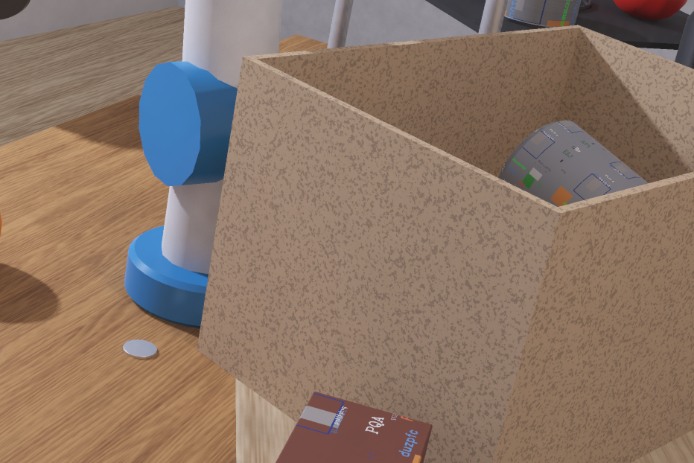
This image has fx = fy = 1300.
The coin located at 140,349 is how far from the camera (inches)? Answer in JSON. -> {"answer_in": 35.9}
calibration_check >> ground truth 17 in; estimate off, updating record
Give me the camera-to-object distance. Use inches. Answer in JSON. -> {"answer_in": 17}
